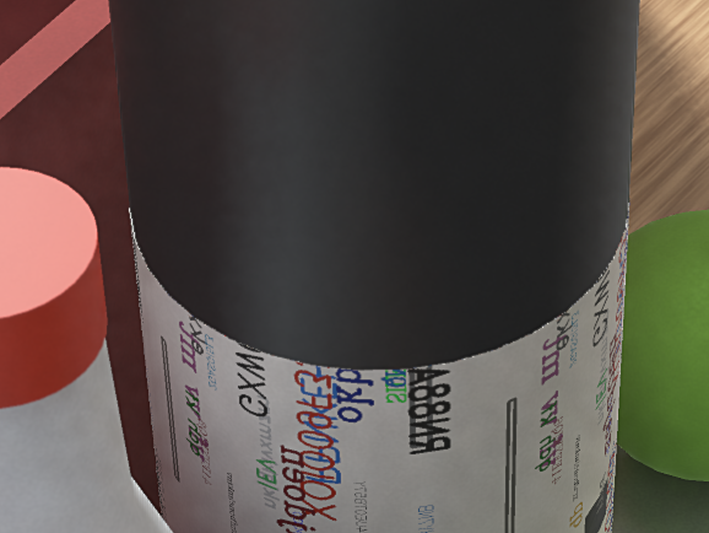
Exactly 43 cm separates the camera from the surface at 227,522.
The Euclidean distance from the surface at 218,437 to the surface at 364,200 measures 5.9 cm.
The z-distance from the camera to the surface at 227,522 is 43 cm.
